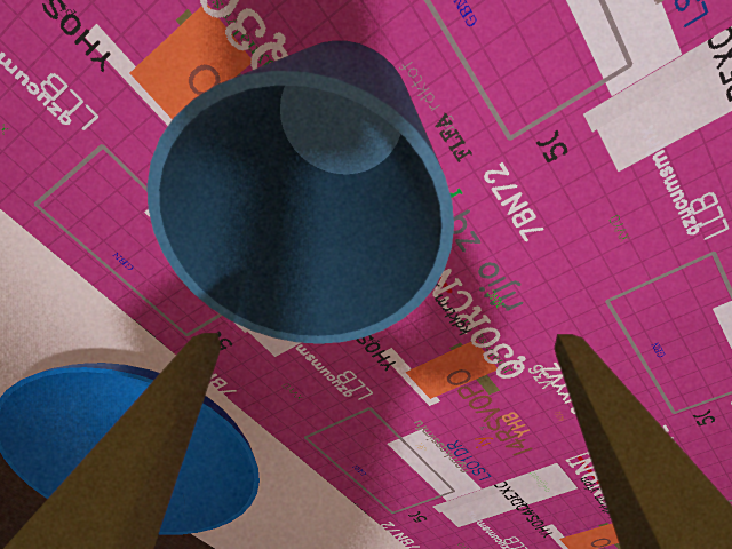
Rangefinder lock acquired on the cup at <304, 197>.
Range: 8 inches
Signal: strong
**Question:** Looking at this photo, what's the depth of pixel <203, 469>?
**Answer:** About 13 inches

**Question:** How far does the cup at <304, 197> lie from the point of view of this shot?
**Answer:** 8 inches

